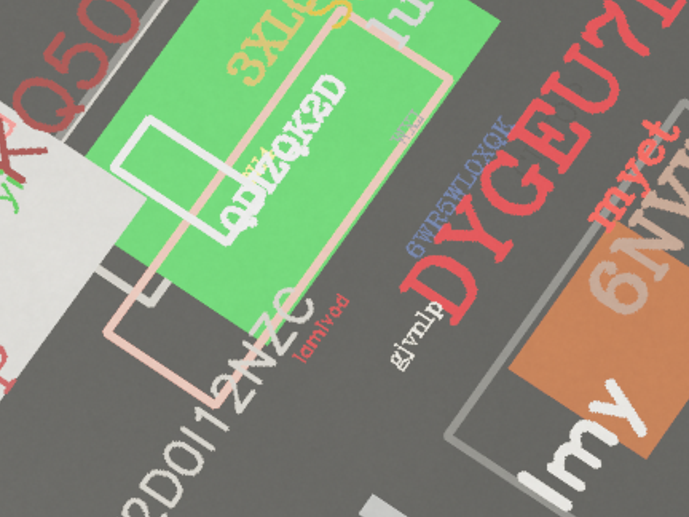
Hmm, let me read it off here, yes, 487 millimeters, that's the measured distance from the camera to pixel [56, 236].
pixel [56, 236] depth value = 487 millimeters.
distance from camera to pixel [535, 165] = 488 millimeters.
